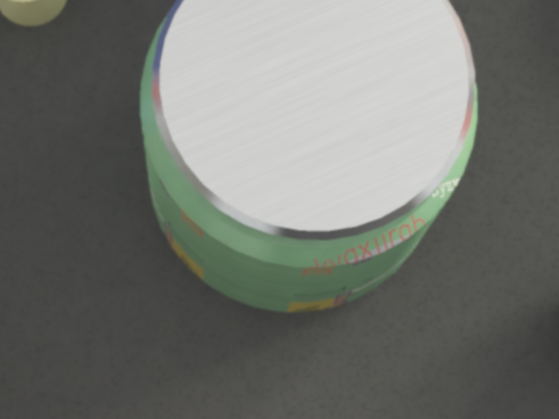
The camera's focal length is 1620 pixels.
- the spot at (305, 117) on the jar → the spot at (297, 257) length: 37 millimetres.
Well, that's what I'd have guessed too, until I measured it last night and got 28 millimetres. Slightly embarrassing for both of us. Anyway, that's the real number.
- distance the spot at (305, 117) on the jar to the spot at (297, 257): 28 millimetres.
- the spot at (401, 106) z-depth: 310 millimetres.
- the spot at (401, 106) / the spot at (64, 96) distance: 107 millimetres.
